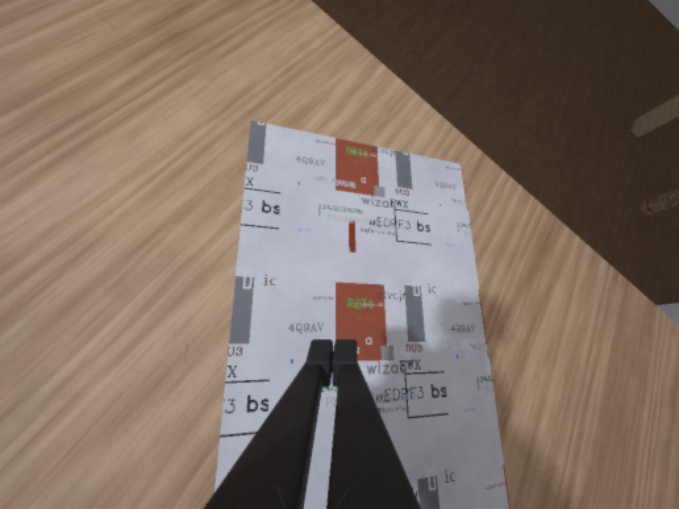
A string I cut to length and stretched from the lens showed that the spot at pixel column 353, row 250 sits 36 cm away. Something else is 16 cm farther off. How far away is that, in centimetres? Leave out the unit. 52
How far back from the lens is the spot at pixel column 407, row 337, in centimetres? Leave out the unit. 35
